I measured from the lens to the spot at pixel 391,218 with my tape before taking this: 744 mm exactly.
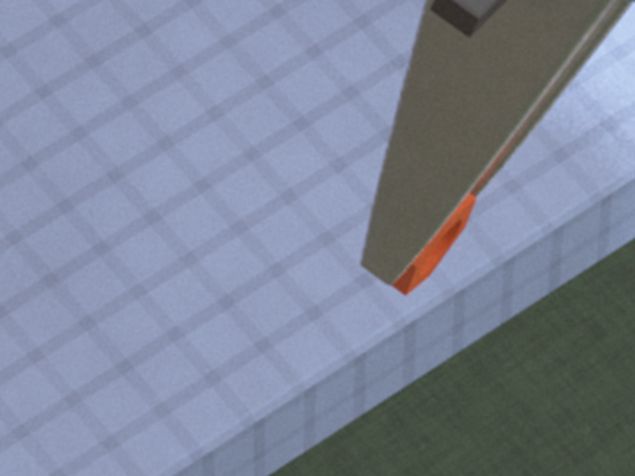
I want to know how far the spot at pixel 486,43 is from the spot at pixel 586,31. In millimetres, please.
about 16 mm
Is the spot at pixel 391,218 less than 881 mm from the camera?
yes
